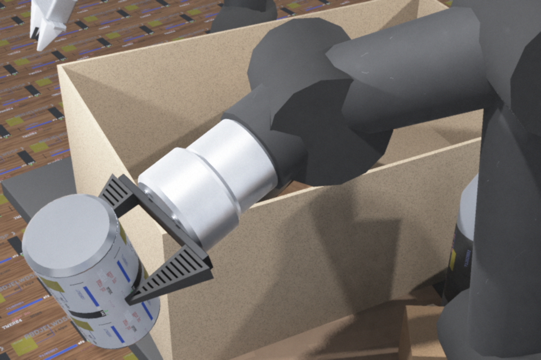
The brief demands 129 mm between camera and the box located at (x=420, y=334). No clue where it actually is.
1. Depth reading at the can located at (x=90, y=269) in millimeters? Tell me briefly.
534 mm from the camera.
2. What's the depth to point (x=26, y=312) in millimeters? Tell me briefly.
About 2327 mm.
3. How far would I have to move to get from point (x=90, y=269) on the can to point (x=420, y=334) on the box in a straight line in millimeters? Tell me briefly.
Just about 482 mm.
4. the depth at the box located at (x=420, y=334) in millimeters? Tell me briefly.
About 907 mm from the camera.
